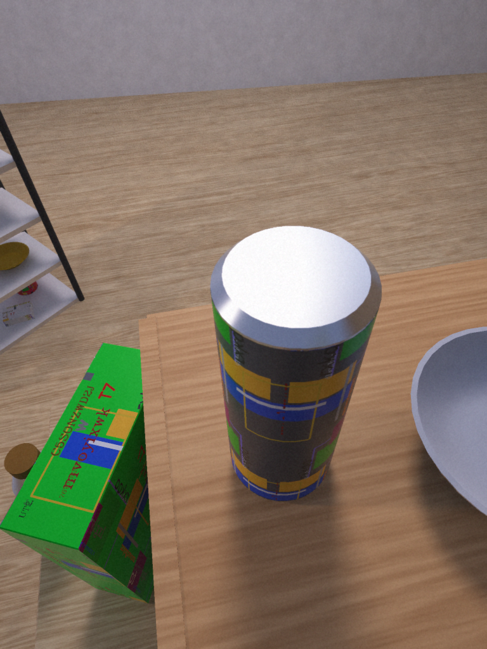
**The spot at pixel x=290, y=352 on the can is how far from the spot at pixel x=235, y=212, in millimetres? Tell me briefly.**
My estimate is 1859 mm.

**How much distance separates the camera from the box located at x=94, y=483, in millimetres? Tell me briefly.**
299 mm.

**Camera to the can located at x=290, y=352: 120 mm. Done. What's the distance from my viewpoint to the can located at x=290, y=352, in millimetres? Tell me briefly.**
120 mm.

